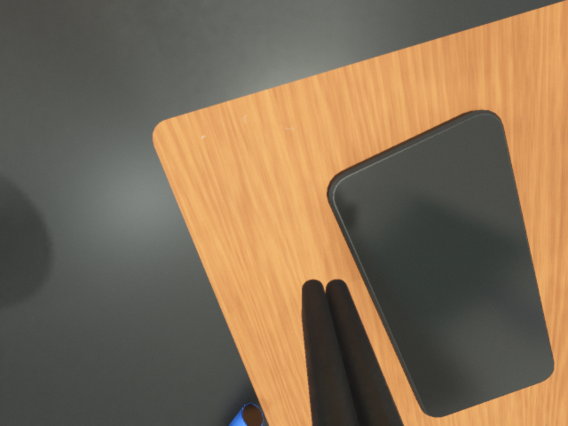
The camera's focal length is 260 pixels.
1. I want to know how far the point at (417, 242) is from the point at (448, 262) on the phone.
~1.9 cm
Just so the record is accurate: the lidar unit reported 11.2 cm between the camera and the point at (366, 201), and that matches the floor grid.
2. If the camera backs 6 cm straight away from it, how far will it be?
17.2 cm
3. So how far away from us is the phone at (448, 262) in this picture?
~12.2 cm
